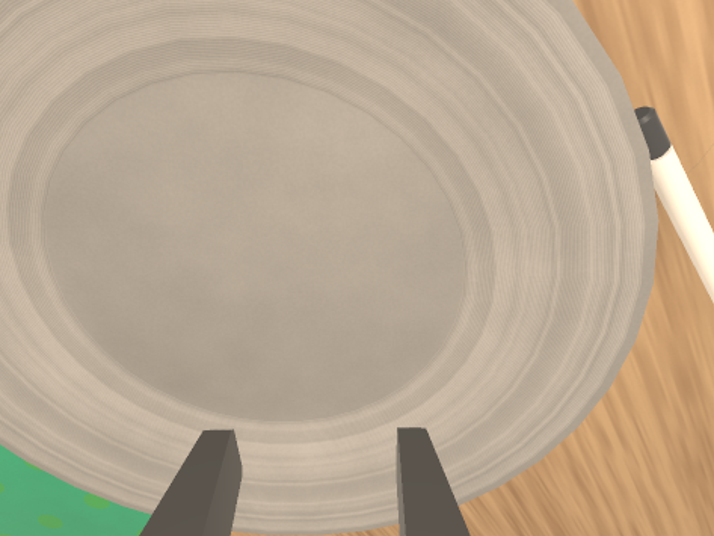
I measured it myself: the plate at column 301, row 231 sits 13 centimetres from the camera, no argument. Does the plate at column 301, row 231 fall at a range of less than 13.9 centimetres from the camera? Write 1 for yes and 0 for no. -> 1
